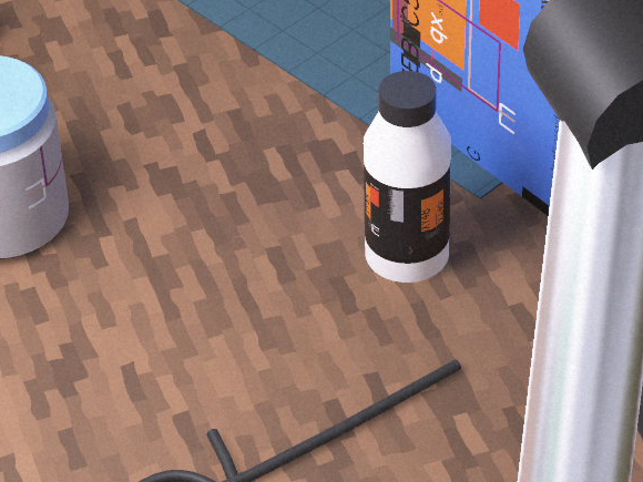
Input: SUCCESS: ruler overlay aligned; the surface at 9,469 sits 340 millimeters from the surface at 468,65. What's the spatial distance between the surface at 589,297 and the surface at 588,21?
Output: I get 98 millimeters.
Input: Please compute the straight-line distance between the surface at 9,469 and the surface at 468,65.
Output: It comes to 340 millimeters.
